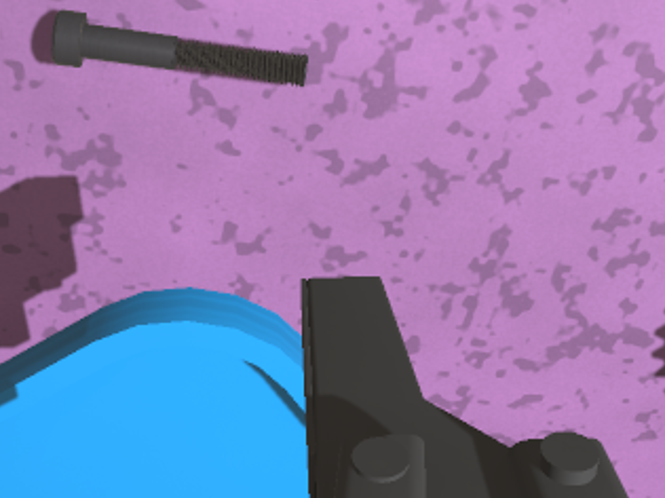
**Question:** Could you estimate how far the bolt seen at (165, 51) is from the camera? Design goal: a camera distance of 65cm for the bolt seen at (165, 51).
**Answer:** 15.9cm

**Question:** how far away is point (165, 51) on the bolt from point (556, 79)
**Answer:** 7.1cm

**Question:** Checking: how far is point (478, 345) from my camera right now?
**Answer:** 20.8cm

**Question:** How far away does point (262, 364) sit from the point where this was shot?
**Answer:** 19.2cm

